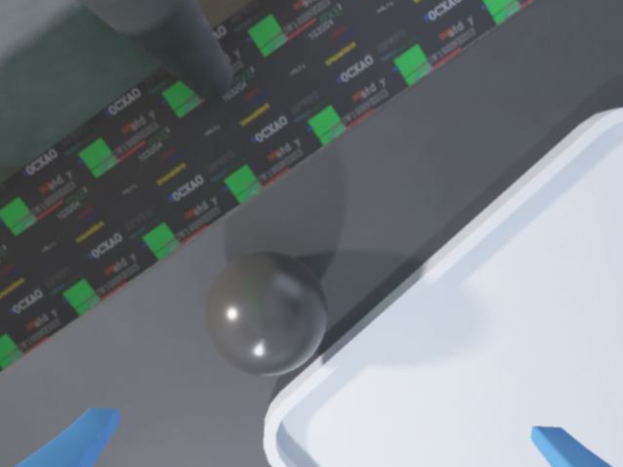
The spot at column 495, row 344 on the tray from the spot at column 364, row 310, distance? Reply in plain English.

It's about 8.6 centimetres.

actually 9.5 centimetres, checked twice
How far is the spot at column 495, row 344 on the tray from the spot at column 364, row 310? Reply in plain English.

9.5 centimetres

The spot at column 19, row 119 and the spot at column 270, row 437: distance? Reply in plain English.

Straight line: 75 centimetres.

